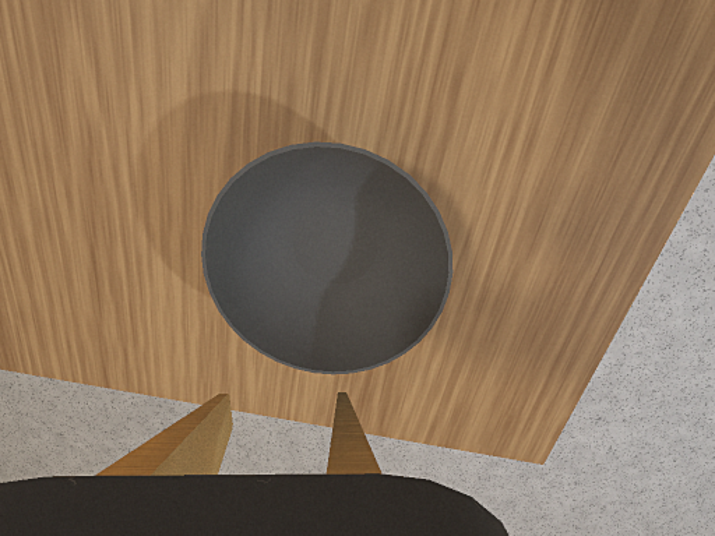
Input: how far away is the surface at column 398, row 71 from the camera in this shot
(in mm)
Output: 270 mm
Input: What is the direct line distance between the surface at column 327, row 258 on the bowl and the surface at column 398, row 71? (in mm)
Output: 160 mm
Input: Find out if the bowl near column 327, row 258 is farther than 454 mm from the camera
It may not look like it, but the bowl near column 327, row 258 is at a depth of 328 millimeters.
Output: No
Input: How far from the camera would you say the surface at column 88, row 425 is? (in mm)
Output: 1432 mm
